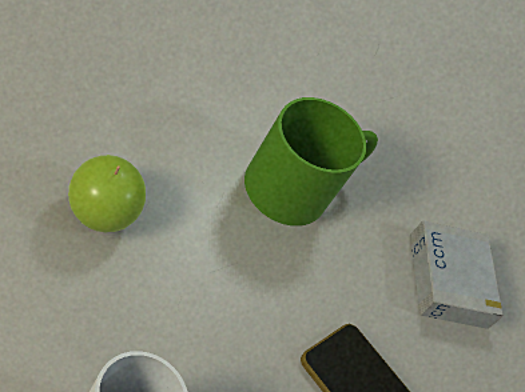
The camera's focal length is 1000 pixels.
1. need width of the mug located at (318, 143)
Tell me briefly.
0.083 metres wide.
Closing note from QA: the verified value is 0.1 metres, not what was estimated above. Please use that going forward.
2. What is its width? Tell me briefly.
0.1 metres
